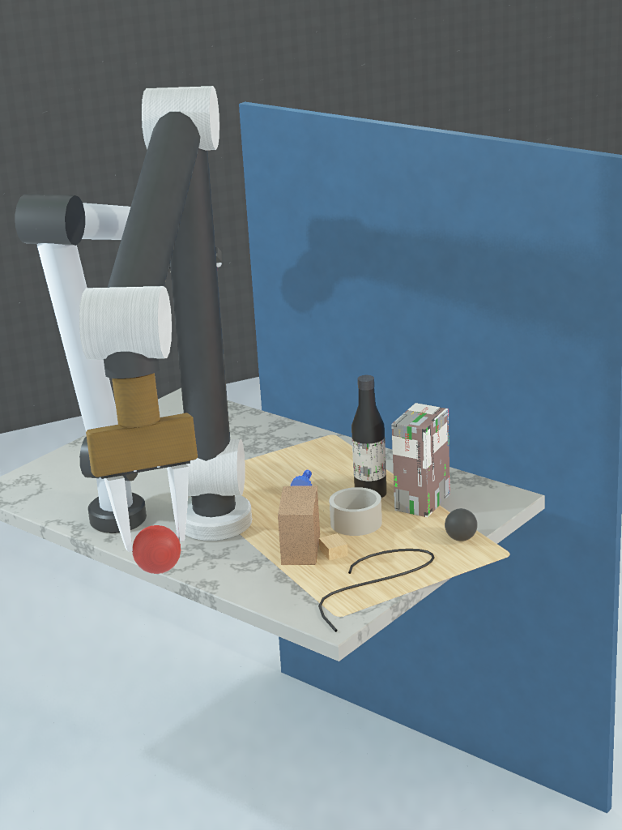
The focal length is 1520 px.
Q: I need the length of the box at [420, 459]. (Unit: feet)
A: 0.7
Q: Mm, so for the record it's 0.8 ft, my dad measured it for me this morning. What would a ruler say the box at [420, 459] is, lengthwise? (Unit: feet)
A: 0.8
